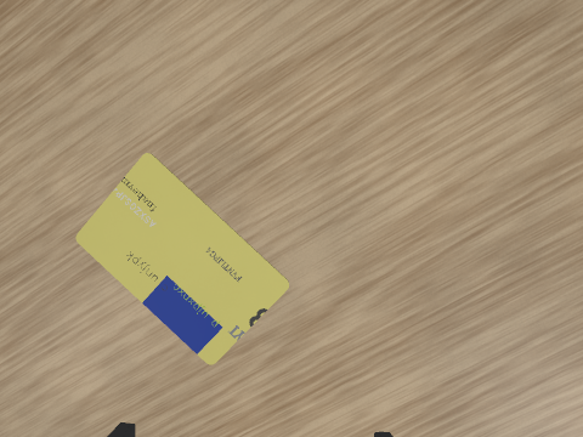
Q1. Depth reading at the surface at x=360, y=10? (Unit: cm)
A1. 18.9 centimetres

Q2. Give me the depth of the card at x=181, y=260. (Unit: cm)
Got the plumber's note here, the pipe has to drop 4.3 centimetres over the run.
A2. 20.6 centimetres

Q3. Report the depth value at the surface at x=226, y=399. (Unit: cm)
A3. 21.4 centimetres

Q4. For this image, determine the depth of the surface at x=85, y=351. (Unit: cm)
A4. 21.6 centimetres

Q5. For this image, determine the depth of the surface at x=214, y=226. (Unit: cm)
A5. 20.3 centimetres

